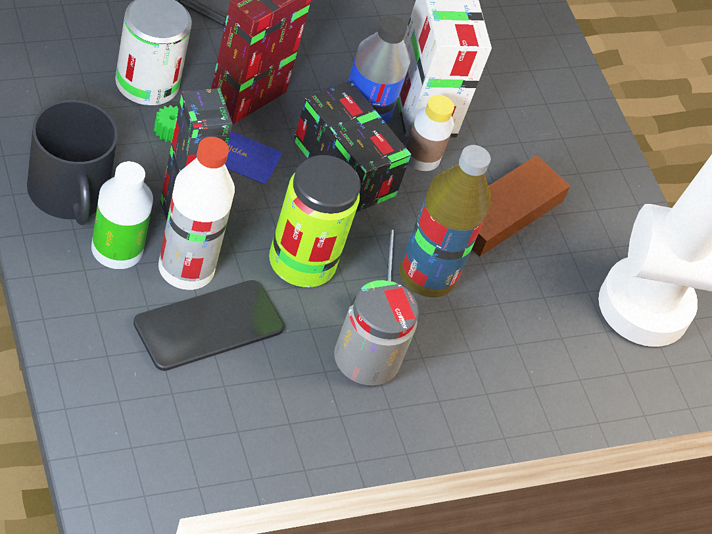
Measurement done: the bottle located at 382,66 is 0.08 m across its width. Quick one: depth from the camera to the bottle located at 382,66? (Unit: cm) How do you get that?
Actual size = 8.0 cm, as given
Edges: (355, 58), (405, 75)
Size in the image = √((405 − 355)² + (75 − 58)²) = 53 px
Focal length ≈ 1750 px
Depth = focal length × actual size / size in the image = 1750 × 8.0 / 53 = 264.2 cm
